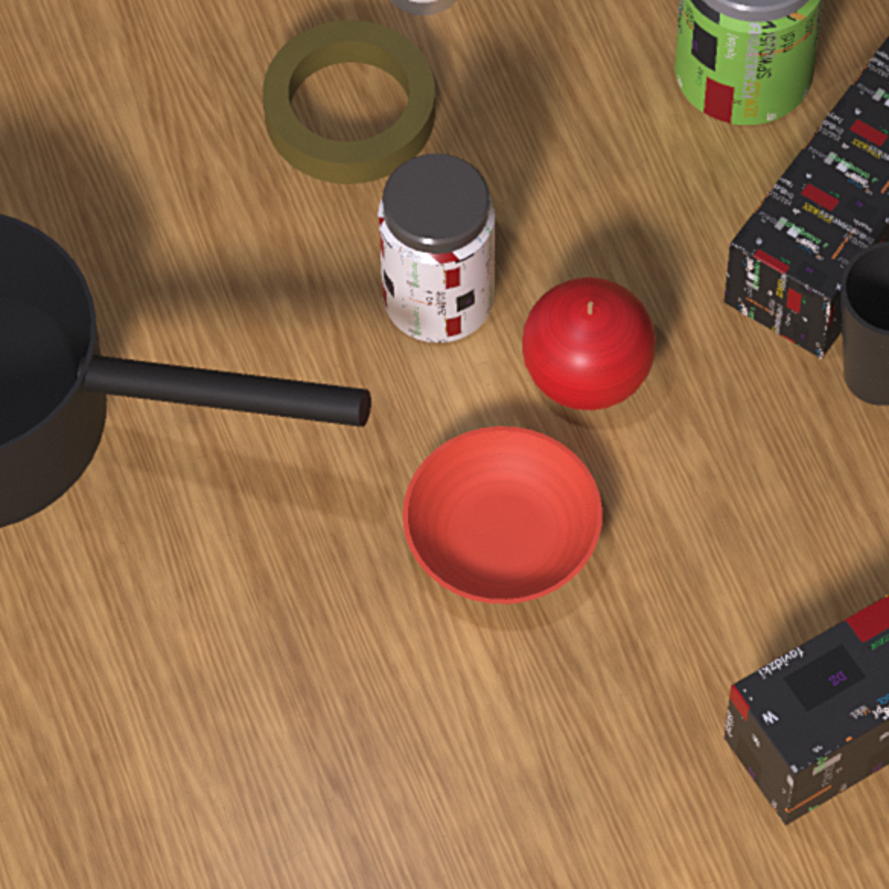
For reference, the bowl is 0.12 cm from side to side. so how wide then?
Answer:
I think there's been a mix-up: it looks like 0.12 m, not 0.12 cm.
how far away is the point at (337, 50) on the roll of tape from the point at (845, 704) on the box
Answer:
0.57 m
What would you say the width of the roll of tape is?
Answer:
0.11 m
